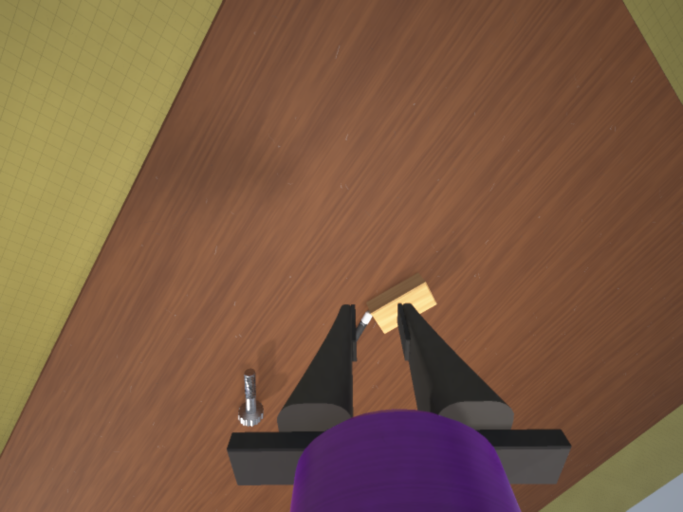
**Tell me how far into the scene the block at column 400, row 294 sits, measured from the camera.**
34.8cm.

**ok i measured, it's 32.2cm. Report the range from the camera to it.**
32.2cm.

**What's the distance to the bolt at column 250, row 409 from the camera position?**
35.1cm.

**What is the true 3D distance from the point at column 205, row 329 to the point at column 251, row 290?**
6cm.

